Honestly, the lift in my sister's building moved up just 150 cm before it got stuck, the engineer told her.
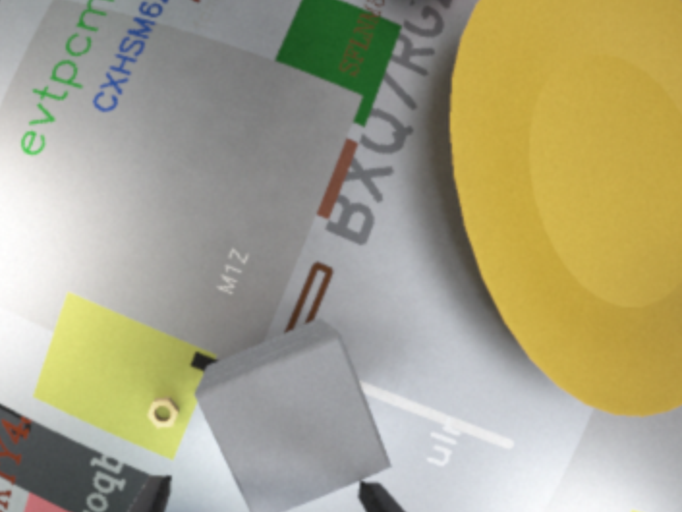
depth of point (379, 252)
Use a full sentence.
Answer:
The distance from the camera to point (379, 252) is 17.8 cm.
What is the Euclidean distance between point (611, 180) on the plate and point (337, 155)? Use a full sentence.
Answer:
The distance from point (611, 180) on the plate to point (337, 155) is 11.8 cm.
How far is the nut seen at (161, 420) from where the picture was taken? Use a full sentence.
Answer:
The nut seen at (161, 420) has a depth from the camera of 16.1 cm.
